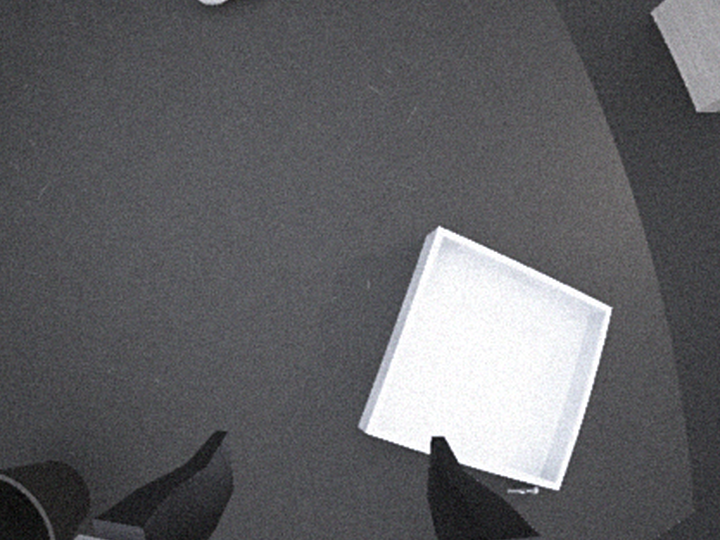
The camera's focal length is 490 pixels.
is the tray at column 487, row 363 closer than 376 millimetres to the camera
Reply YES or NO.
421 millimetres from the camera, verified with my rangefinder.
NO
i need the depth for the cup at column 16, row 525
Approx. 287 millimetres
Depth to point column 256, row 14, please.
Approx. 441 millimetres
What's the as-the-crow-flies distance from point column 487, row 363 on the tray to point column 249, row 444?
Approx. 216 millimetres
